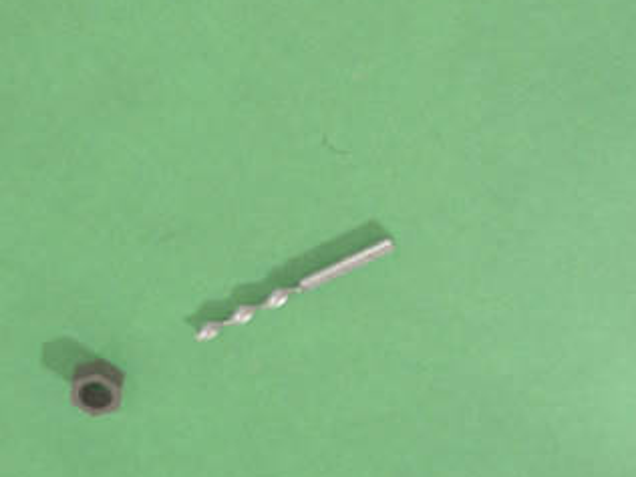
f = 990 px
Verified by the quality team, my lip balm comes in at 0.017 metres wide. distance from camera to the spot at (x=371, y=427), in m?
0.268

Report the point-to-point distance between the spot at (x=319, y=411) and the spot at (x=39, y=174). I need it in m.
0.097

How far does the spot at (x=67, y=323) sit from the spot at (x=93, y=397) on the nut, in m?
0.023

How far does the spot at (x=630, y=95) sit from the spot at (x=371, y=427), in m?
0.109

